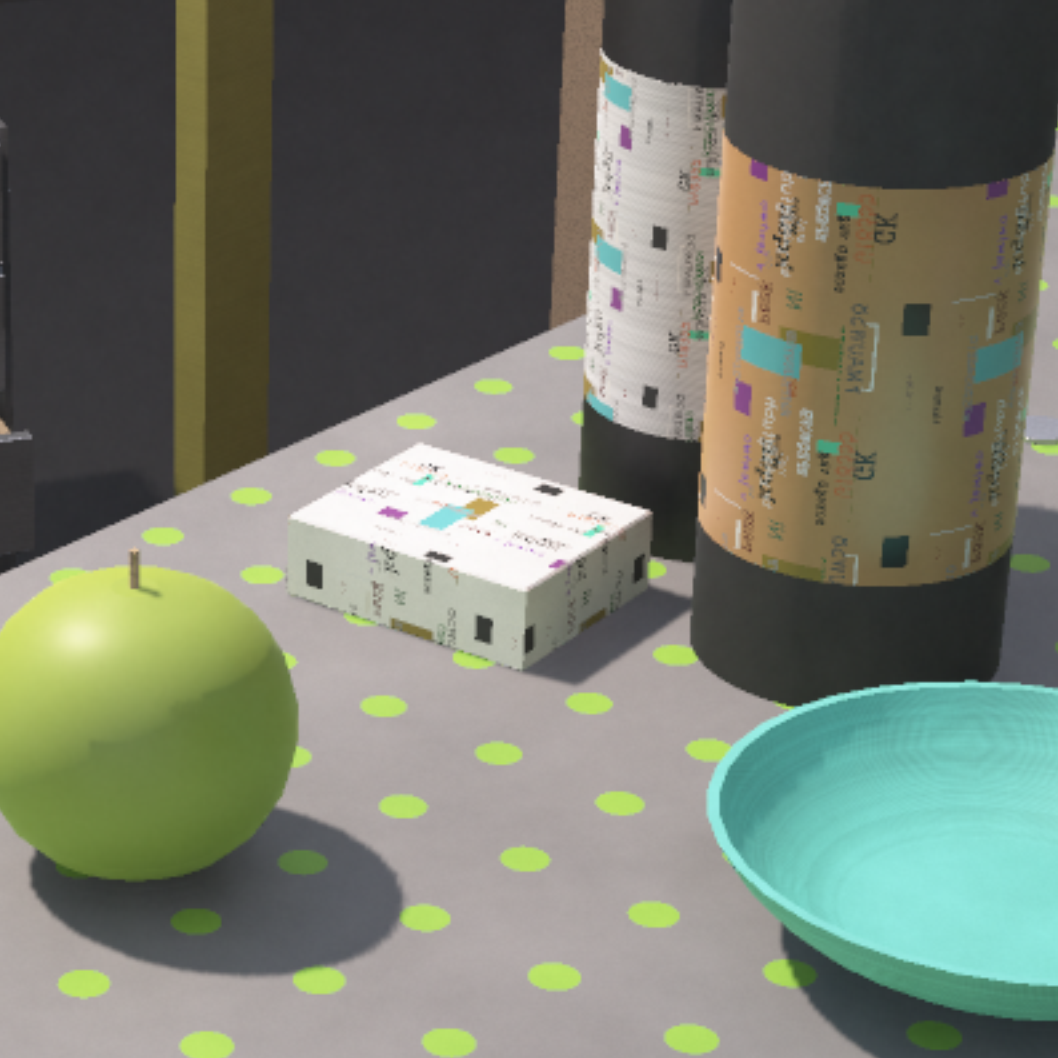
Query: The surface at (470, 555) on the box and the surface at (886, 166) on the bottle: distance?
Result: 174mm
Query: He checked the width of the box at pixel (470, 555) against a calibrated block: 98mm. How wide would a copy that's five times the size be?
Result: 490mm
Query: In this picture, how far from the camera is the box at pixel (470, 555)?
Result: 1073mm
